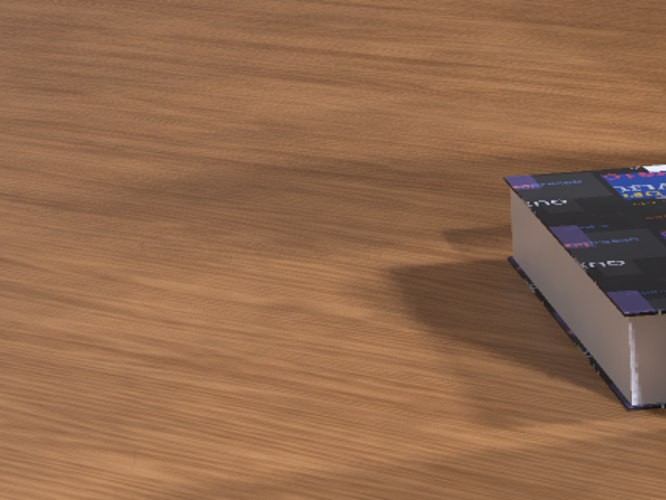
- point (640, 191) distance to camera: 111.7 cm
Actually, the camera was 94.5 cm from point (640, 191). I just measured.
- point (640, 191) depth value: 94.5 cm
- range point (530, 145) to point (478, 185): 6.1 cm
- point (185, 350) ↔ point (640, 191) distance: 13.3 cm
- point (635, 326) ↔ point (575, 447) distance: 3.9 cm
